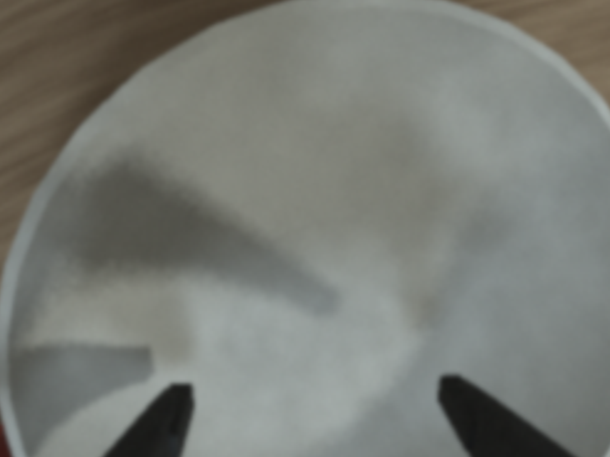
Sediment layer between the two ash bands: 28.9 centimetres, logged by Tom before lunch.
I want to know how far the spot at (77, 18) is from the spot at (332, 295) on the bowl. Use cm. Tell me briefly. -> 10.5 centimetres or so.
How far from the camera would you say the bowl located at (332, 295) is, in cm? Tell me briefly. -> 14.3 centimetres, roughly.
